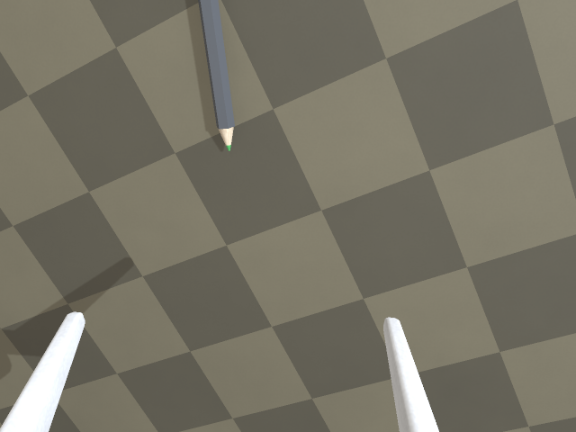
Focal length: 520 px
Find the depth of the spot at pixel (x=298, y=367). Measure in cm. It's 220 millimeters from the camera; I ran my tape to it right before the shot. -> 22 centimeters
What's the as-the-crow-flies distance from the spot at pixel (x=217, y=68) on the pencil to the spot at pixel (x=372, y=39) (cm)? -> 5 centimeters
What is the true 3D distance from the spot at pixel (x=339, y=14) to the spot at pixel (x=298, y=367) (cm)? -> 14 centimeters
